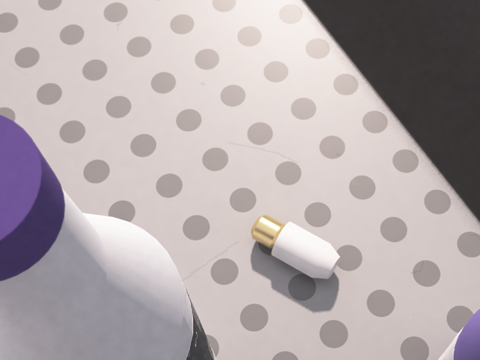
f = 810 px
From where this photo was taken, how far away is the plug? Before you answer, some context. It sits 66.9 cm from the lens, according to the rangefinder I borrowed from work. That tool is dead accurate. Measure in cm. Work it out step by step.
Depth ≈ 66.9 cm (given)
No estimate is needed, so the answer is 66.9 cm.
